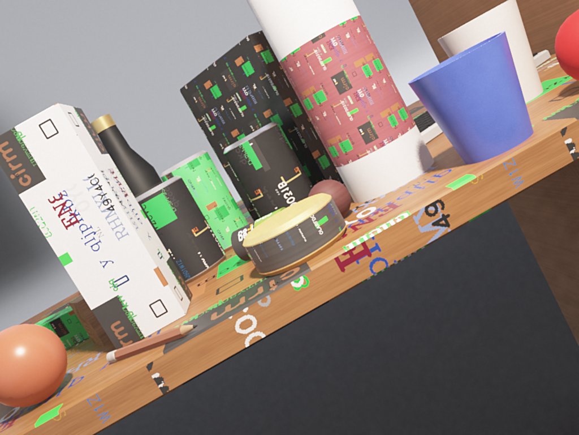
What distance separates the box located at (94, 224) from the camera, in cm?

It's roughly 49.1 cm from the lens.

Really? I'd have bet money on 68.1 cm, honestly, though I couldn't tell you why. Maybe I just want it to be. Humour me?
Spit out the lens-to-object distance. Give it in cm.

49.1 cm.

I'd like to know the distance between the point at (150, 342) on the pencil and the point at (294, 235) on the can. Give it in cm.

About 14 cm, straight-line.

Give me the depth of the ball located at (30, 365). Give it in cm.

45.8 cm or so.

